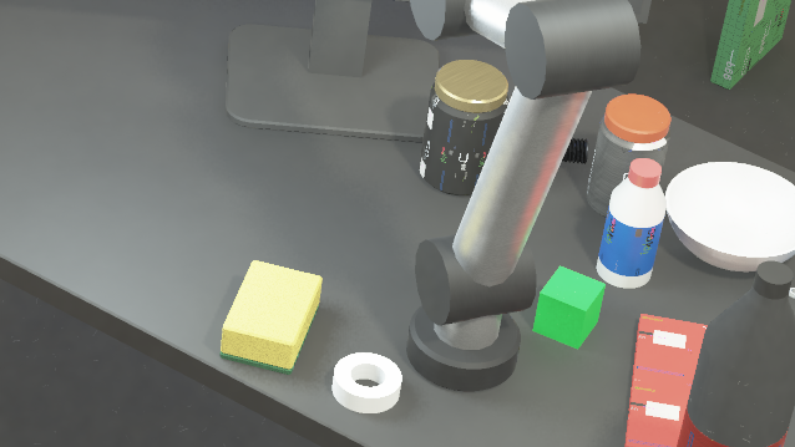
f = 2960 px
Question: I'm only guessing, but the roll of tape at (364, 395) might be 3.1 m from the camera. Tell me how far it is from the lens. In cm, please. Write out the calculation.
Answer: True span ≈ 6.0 cm
Endpoints: (334, 378), (399, 387)
Span in pixels = √((399 - 334)² + (387 - 378)²) = 66 px
Depth = focal length × true span / span in pixels = 2960 × 6.0 / 66 = 269.1 cm
